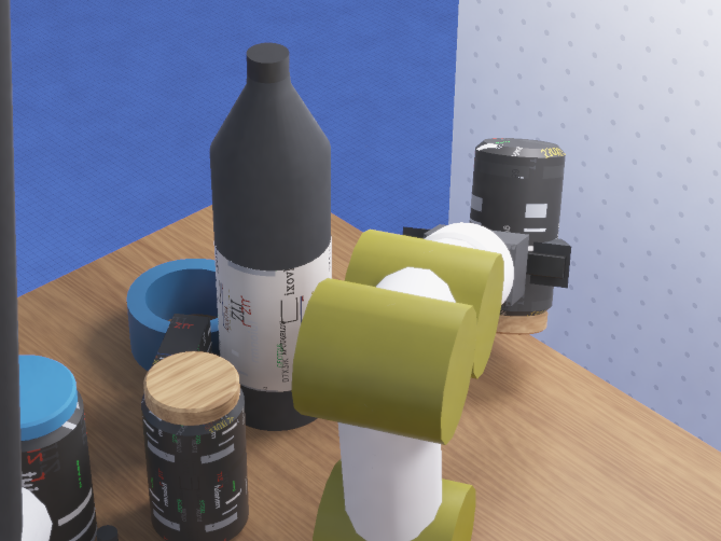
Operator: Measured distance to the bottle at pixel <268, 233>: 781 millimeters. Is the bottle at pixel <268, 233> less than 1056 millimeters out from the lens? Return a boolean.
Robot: true
